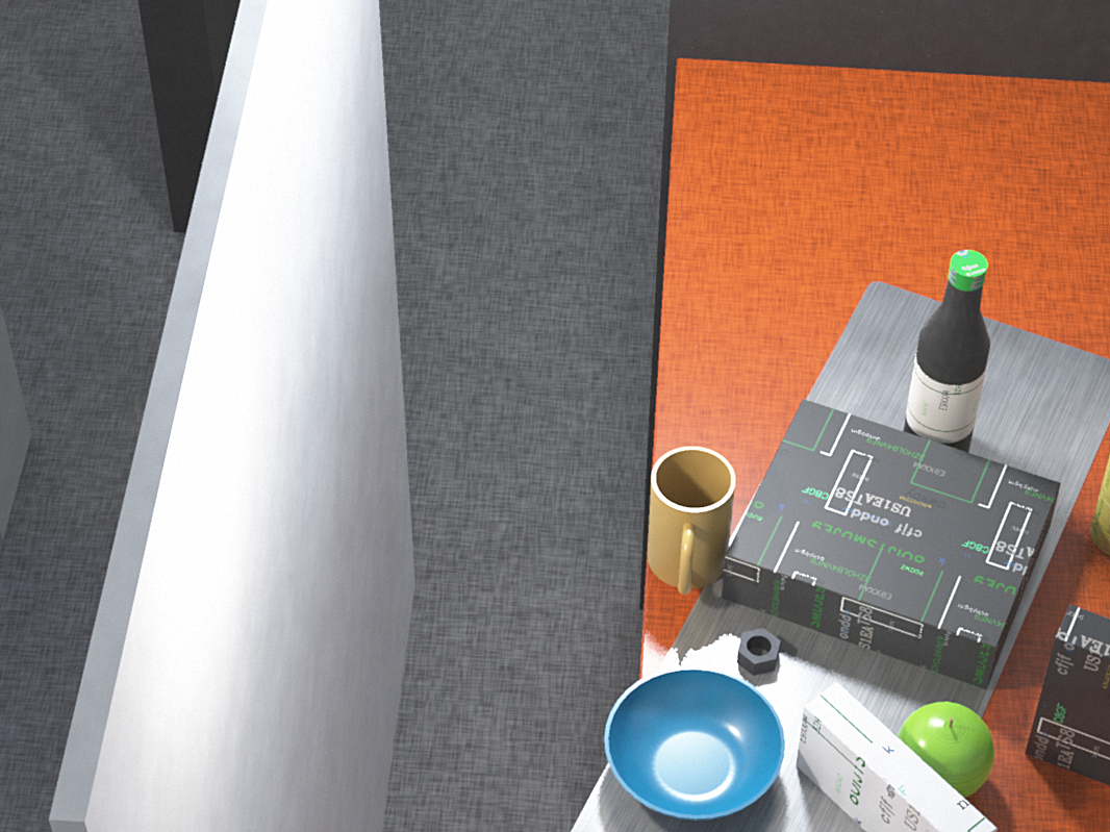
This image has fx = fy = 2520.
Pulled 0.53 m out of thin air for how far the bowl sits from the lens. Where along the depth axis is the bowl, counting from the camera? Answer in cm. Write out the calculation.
Actual size ≈ 14.0 cm
Edges: (605, 743), (784, 743)
Size in the image = 784 − 605 = 179 px
Distance from the camera = focal length × actual size ÷ size in the image = 2520 × 14.0 ÷ 179 = 197.1 cm
